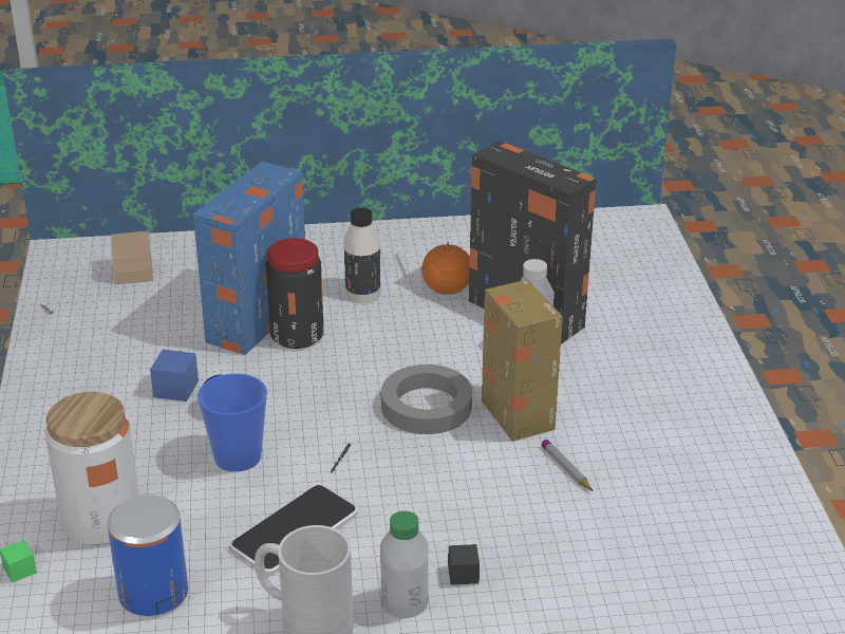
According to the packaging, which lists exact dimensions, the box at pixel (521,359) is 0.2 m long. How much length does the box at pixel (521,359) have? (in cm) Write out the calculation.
Physical size ≈ 20.0 cm (your figure)
So the length is 20.0 cm.
